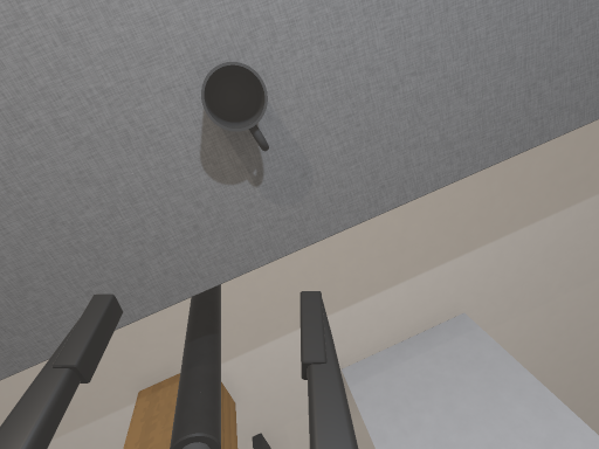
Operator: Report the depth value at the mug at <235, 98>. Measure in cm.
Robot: The camera is 43.1cm from the mug at <235, 98>.
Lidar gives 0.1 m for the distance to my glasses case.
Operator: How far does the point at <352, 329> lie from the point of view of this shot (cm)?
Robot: That's 167.5cm.
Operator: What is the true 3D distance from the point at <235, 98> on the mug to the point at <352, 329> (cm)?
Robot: 145.3cm or so.
